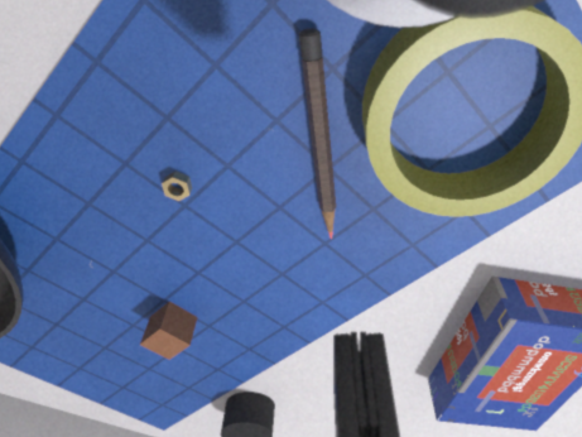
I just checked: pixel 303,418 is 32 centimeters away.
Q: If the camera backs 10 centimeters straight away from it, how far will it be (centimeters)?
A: 42
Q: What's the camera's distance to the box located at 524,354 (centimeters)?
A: 21.7
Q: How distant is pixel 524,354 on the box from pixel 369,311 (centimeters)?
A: 8.1
